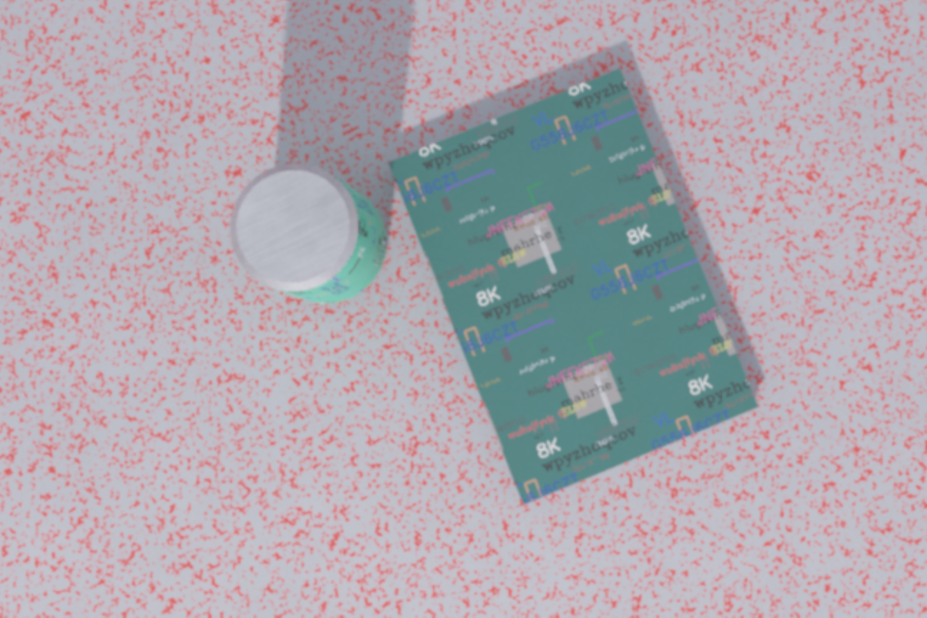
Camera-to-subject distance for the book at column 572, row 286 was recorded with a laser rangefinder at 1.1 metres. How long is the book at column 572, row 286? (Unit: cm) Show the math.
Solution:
Distance from the camera = 110.0 cm (given)
Endpoints: (503, 117), (640, 455)
Span in pixels = √((640 - 503)² + (455 - 117)²) = 365 px
Focal length ≈ 2820 px
Real span = distance from the camera · span in pixels / focal length = 110.0 · 365 / 2820 = 14.2 cm
